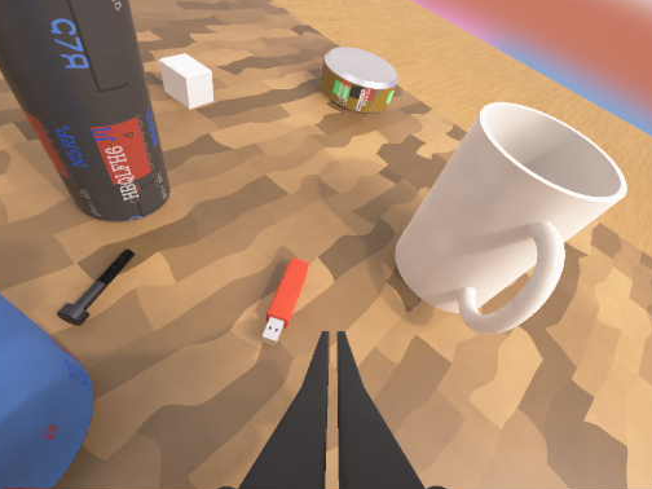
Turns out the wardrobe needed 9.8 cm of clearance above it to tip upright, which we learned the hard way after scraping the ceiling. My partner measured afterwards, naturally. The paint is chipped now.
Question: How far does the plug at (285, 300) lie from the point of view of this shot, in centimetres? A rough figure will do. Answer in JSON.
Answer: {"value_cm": 18}

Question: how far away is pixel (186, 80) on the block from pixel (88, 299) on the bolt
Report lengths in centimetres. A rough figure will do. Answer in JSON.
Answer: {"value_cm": 19}

